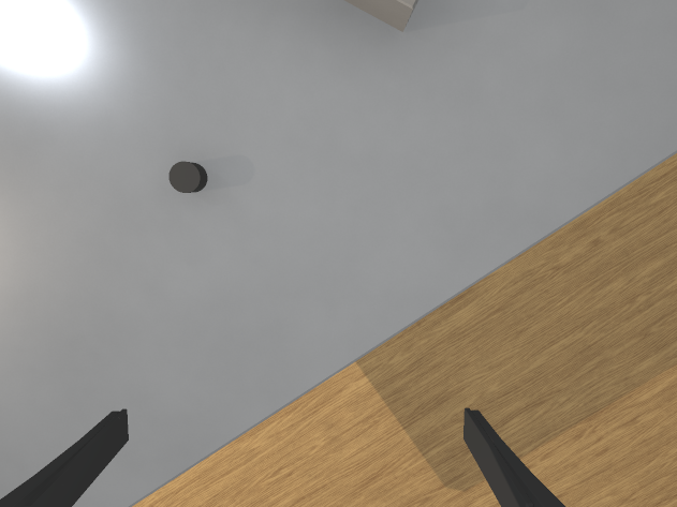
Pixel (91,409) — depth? Roughly 0.25 m
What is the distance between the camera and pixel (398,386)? Roughly 1.225 m
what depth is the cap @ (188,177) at Roughly 0.217 m
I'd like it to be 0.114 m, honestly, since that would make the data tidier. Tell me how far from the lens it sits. Roughly 0.217 m
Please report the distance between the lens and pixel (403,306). Roughly 0.241 m
